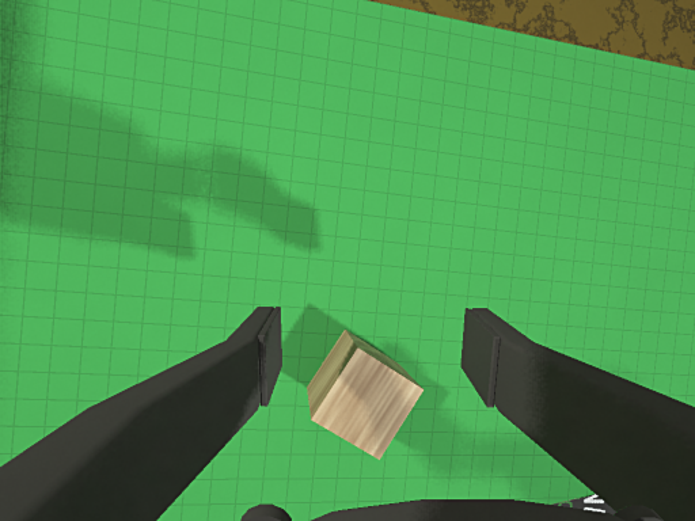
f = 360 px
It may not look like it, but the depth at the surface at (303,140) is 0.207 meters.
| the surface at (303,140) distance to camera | 0.207 meters |
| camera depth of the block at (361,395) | 0.175 meters |
